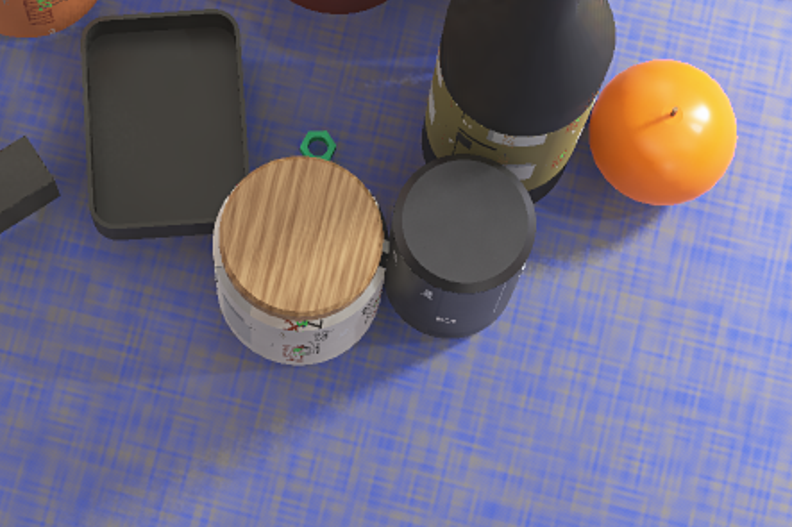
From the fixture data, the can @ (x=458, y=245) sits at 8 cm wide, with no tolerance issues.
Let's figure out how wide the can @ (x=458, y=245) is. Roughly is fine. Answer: 8 cm.
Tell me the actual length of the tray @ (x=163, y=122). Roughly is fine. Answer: 15 cm.
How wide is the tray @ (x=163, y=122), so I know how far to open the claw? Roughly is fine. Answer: 10 cm.
